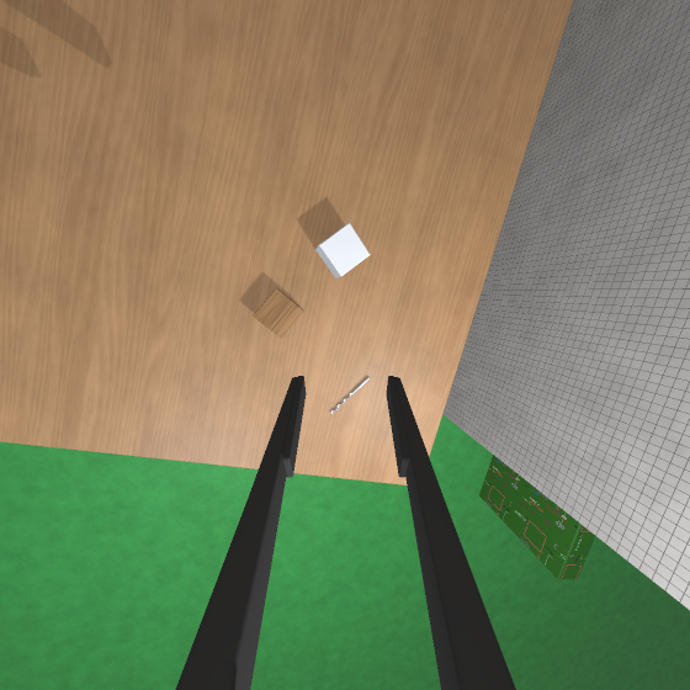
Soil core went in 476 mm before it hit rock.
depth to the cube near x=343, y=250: 286 mm
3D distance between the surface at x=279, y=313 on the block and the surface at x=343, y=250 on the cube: 93 mm
